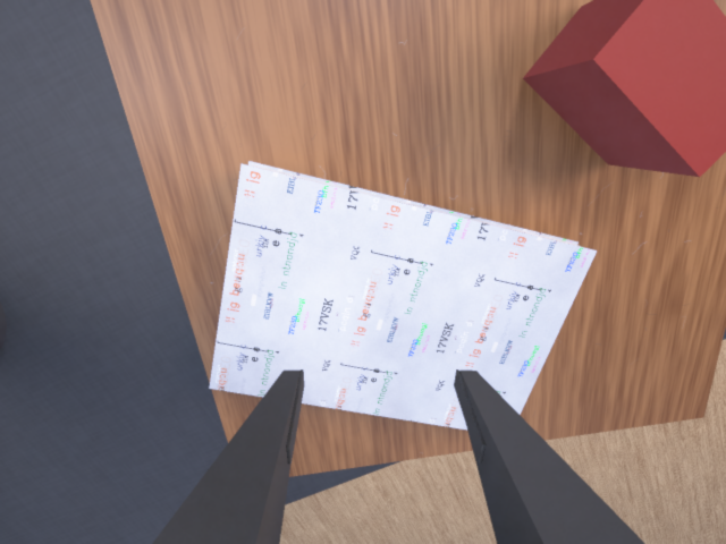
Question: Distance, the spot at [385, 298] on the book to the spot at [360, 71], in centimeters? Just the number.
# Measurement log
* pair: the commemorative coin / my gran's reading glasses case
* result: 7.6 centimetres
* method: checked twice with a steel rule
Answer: 13.3

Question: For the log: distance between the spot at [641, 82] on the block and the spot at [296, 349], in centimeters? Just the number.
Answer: 22.7

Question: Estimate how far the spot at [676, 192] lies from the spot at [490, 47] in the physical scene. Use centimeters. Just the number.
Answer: 15.7

